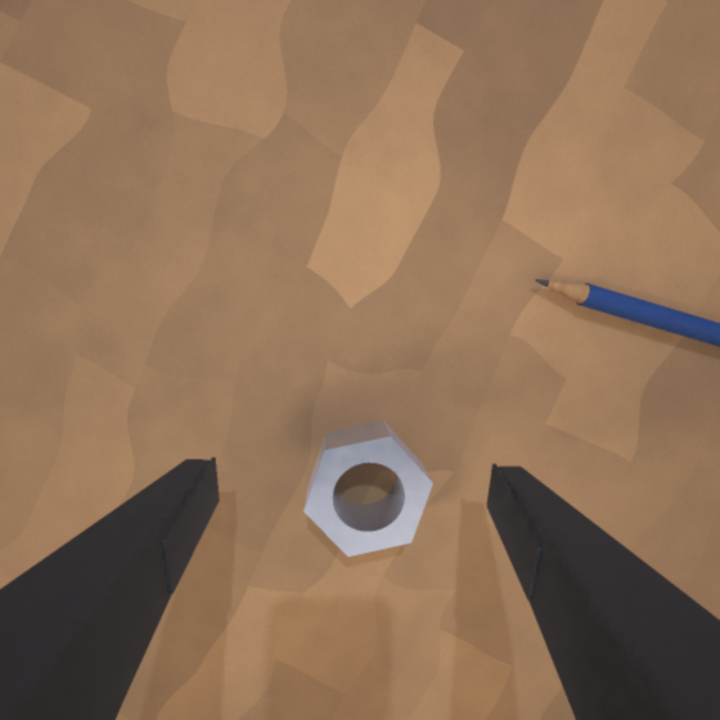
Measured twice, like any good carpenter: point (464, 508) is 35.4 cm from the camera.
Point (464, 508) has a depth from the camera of 35.4 cm.
